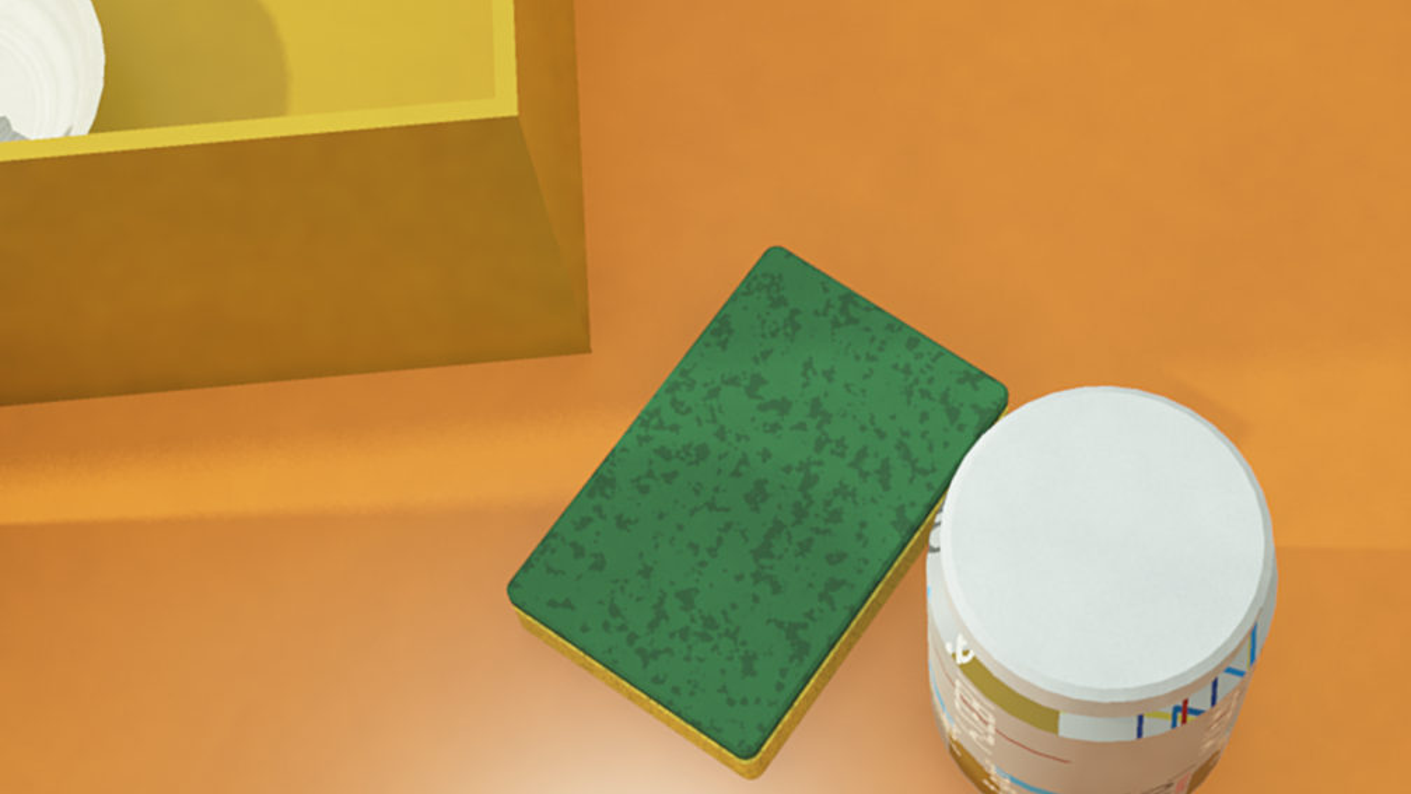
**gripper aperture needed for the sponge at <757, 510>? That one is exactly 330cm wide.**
That 330cm doesn't fit this picture. I'd estimate 7cm.

